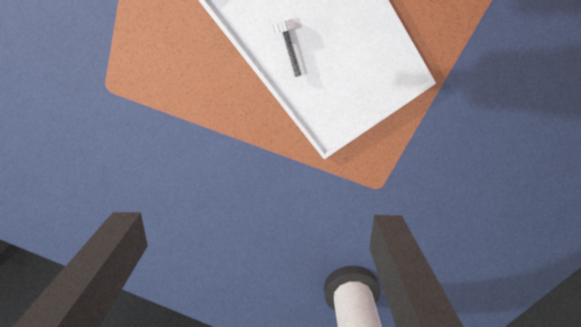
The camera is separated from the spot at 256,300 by 55.8 cm.
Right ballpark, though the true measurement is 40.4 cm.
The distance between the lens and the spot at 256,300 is 40.4 cm.
